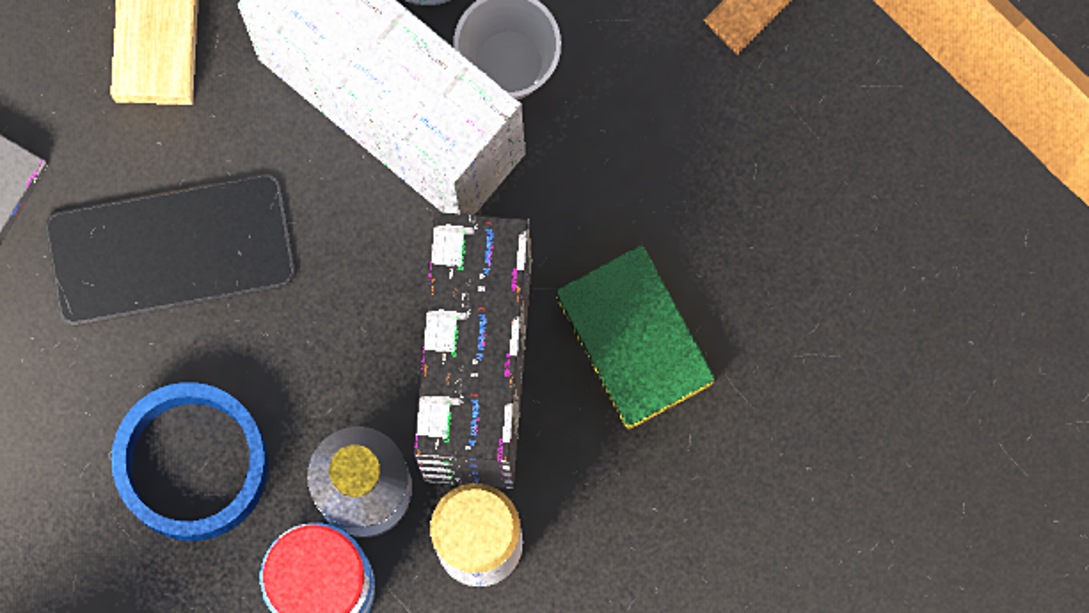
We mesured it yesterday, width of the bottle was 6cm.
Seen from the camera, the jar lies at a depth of 344cm.
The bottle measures 6cm across.
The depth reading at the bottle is 342cm.
